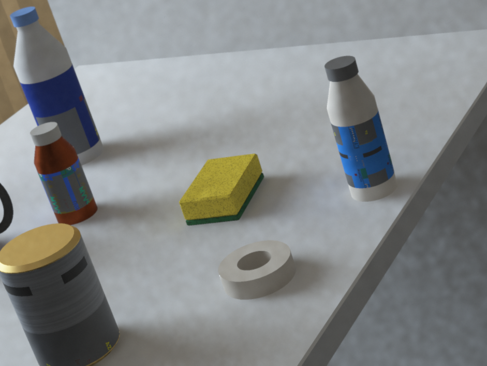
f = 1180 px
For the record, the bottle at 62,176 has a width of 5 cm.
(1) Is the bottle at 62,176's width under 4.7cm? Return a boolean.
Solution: False
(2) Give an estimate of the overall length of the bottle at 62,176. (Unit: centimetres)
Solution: 12.6cm.
